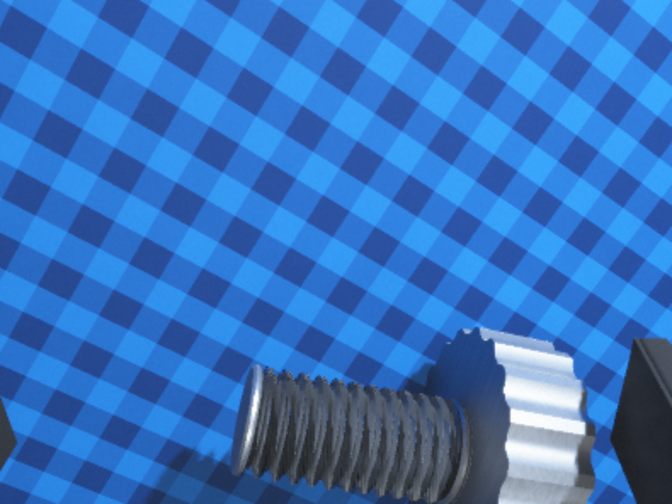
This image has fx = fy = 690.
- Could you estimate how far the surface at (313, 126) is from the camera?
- 13.1 centimeters
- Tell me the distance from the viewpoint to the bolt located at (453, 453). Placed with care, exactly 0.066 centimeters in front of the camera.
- 0.066 centimeters can't be right. It looks like about 12 centimeters.
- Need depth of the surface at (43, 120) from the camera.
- 12.6 centimeters
